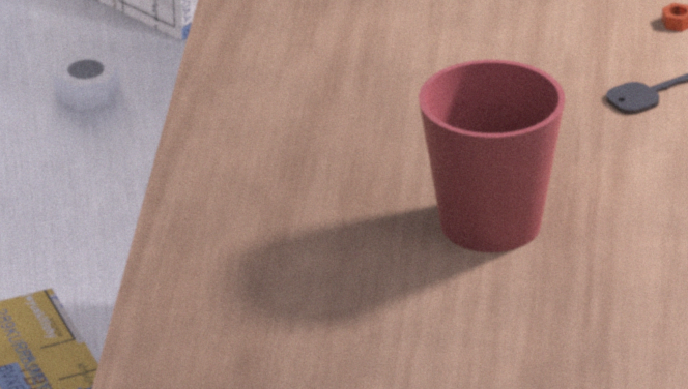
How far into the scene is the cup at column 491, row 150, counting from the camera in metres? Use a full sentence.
The camera sees the cup at column 491, row 150 at a depth of 1.65 meters.
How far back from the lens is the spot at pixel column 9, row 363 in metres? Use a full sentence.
The depth of the spot at pixel column 9, row 363 is 2 meters.
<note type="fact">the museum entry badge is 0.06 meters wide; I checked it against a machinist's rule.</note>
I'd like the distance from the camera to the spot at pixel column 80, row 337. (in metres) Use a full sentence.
Relative to the camera, the spot at pixel column 80, row 337 sits at a depth of 2.02 meters.
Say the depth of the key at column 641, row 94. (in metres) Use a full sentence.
The range from the camera to the key at column 641, row 94 is 1.82 meters.
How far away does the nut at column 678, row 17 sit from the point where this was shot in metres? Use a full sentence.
The z-distance from the camera to the nut at column 678, row 17 is 1.87 meters.
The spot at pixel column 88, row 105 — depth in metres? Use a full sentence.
The distance from the camera to the spot at pixel column 88, row 105 is 2.27 meters.
